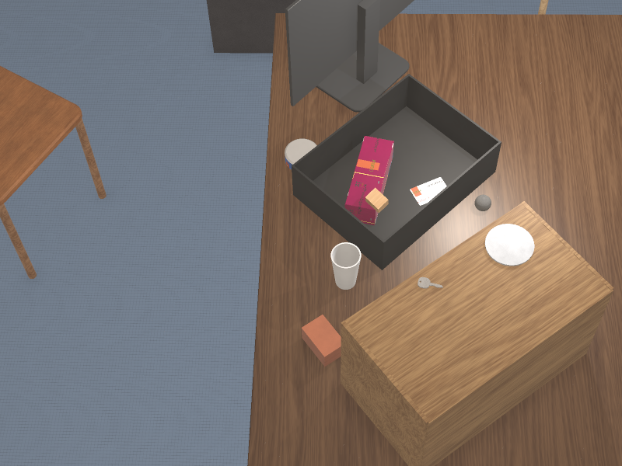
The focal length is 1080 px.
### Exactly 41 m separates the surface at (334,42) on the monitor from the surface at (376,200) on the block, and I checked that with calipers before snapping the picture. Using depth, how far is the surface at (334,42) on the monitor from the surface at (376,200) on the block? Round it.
I think there's been a mix-up: it looks like 41 cm, not 41 m.

